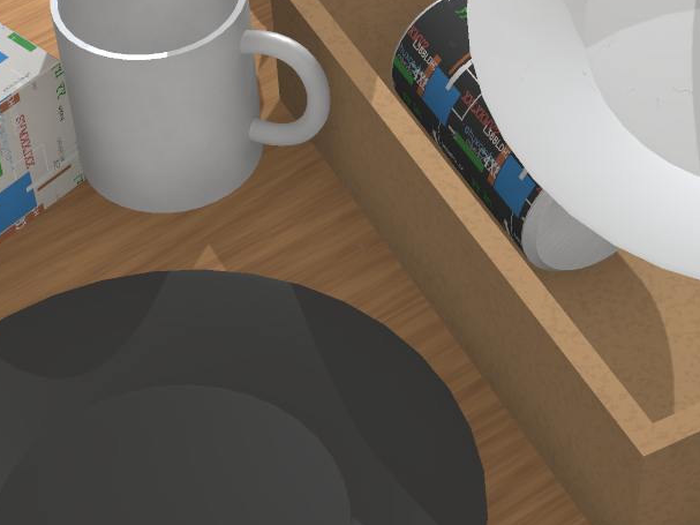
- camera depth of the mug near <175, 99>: 0.828 metres
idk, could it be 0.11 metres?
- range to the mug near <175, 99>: 0.828 metres
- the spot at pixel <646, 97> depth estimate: 0.803 metres
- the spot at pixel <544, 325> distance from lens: 0.723 metres
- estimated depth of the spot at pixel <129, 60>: 0.81 metres
